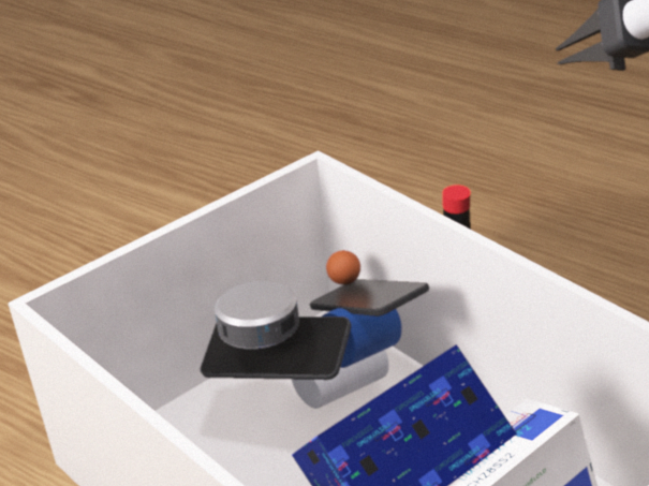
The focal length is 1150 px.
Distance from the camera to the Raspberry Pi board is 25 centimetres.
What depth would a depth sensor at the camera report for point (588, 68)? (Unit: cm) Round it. 197 centimetres.
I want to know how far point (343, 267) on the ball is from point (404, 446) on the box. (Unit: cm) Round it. 37 centimetres.
